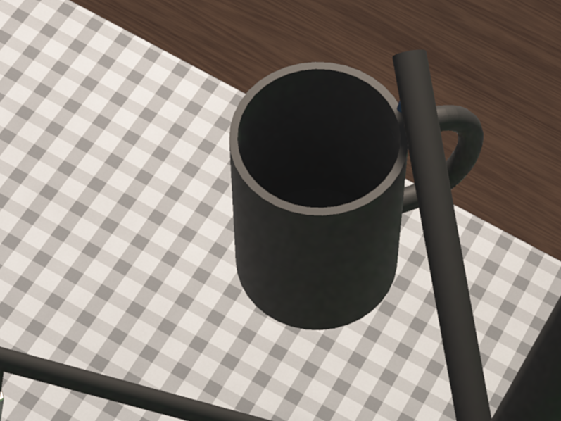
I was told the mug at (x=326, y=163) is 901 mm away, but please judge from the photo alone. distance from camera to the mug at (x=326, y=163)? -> about 827 mm
